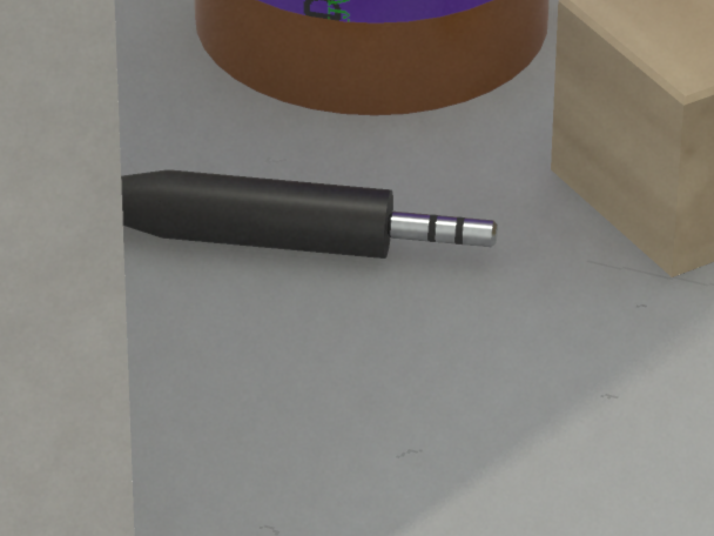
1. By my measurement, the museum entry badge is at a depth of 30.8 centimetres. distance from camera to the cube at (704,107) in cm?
Approximately 47.6 centimetres.
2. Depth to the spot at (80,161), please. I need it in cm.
Approximately 37.9 centimetres.
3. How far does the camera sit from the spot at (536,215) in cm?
Approximately 50.1 centimetres.
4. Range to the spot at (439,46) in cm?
Approximately 51.5 centimetres.
